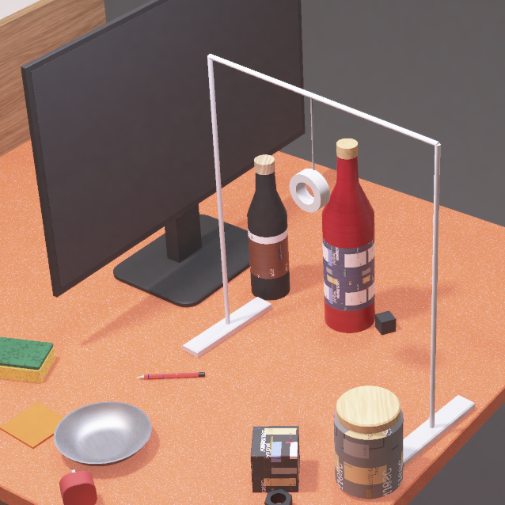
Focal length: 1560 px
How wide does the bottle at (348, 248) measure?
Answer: ~0.07 meters
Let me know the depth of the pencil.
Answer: ~2.22 meters
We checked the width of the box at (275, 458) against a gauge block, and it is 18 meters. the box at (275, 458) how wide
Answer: That 18 meters doesn't fit this picture. I'd estimate 0.06 meters.
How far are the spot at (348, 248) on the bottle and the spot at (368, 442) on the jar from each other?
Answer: ~0.37 meters
